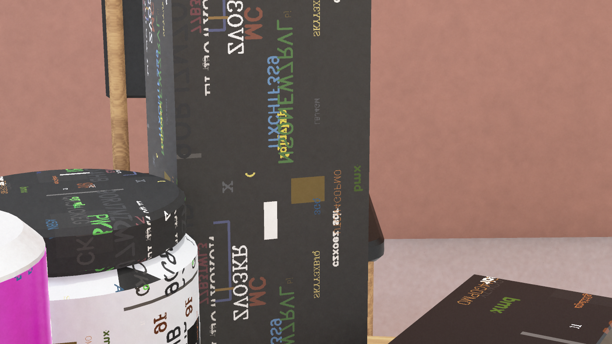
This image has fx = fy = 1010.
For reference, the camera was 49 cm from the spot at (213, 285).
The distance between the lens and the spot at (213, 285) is 49 cm.
